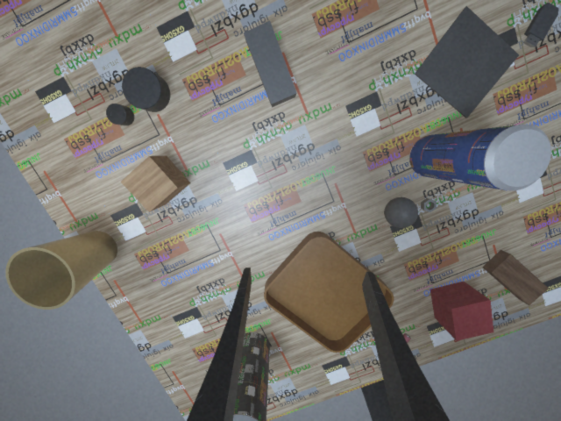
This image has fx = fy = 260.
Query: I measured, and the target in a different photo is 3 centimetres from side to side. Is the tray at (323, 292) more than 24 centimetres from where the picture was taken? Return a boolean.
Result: true
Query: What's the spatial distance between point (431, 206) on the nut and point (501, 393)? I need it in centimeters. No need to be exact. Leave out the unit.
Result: 164
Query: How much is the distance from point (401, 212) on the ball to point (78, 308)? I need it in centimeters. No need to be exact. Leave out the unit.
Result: 149
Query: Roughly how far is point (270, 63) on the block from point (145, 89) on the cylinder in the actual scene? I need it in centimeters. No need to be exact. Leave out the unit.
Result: 14
